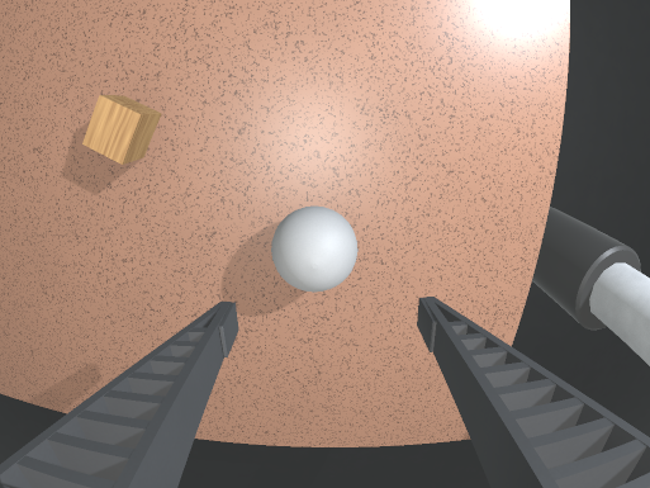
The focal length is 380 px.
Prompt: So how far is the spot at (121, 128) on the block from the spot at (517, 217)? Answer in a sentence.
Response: The vector from the spot at (121, 128) on the block to the spot at (517, 217) has a length of 29.8 cm.

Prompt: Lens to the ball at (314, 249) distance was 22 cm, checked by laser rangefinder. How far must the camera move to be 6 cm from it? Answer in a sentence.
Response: That would be 16 cm.

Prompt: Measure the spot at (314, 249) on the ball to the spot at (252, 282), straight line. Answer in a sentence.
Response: From the spot at (314, 249) on the ball to the spot at (252, 282) it is 8.7 cm.

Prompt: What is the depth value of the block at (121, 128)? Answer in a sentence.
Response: The camera sees the block at (121, 128) at a depth of 20.9 cm.

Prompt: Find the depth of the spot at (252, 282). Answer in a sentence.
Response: The depth of the spot at (252, 282) is 28.7 cm.

